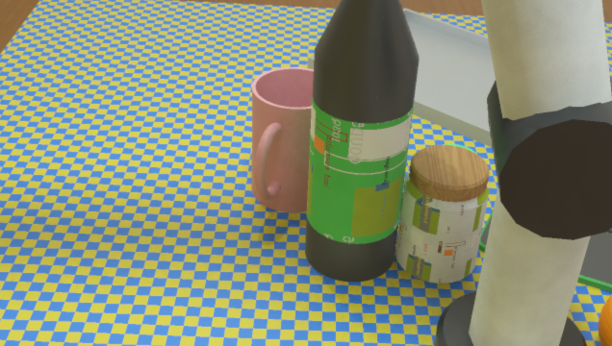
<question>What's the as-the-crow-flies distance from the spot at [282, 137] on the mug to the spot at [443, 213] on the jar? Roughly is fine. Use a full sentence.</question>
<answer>The distance from the spot at [282, 137] on the mug to the spot at [443, 213] on the jar is 16 cm.</answer>
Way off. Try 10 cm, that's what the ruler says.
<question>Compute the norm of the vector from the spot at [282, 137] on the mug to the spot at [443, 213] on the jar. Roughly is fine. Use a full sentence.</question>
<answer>The distance from the spot at [282, 137] on the mug to the spot at [443, 213] on the jar is 10 cm.</answer>
